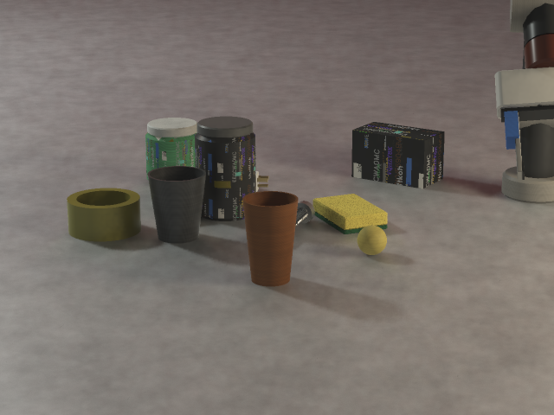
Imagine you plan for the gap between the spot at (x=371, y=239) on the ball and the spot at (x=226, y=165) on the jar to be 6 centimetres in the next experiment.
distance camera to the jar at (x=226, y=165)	179 centimetres
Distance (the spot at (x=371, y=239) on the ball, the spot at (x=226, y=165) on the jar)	26 centimetres
